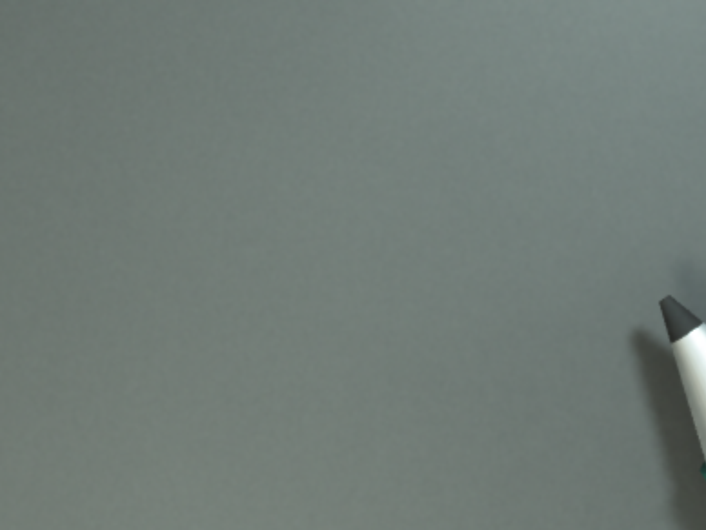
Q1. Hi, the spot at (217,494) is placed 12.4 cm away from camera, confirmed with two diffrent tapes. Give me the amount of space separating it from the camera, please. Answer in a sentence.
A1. The depth is 12.4 cm.

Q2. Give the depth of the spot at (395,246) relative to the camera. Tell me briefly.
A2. 12.4 cm.

